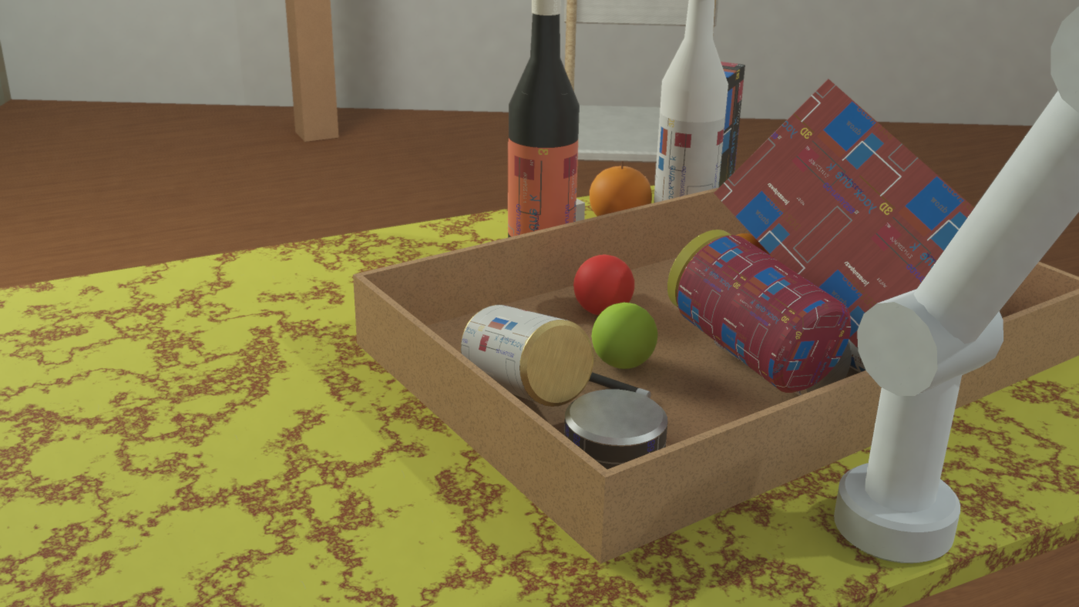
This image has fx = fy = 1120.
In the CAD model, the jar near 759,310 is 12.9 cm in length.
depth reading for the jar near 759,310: 72.8 cm
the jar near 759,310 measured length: 12.9 cm
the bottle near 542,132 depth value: 92.7 cm
